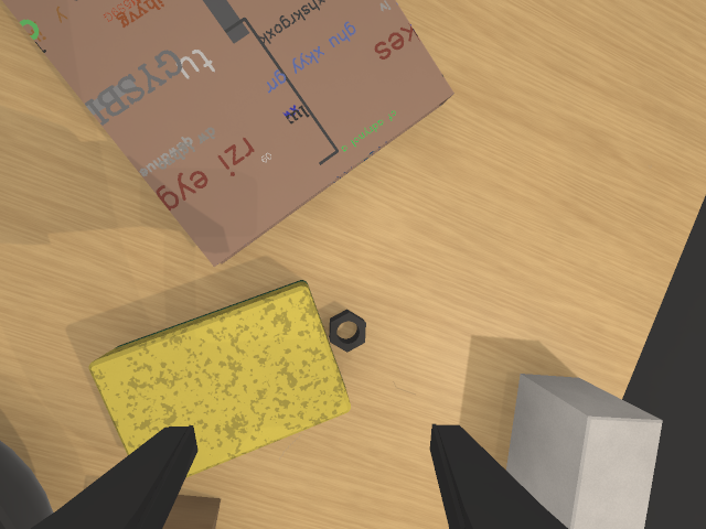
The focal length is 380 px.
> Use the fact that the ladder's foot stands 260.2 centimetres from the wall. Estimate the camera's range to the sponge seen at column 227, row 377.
18.2 centimetres
